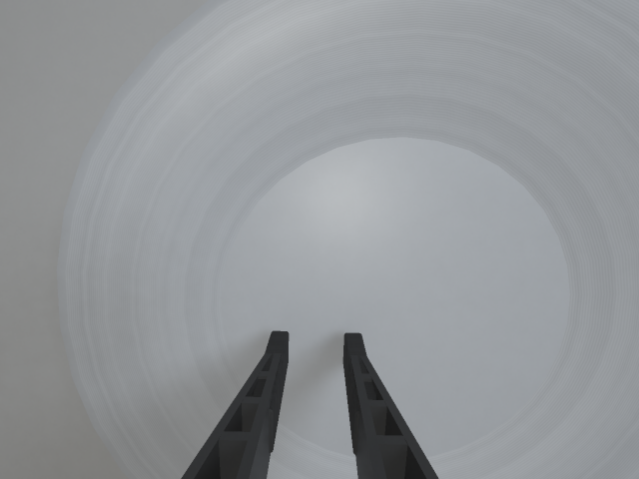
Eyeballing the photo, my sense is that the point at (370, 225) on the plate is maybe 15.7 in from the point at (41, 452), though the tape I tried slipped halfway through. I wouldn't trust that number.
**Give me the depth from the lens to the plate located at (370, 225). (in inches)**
4.9

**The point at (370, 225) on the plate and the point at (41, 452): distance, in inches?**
7.8

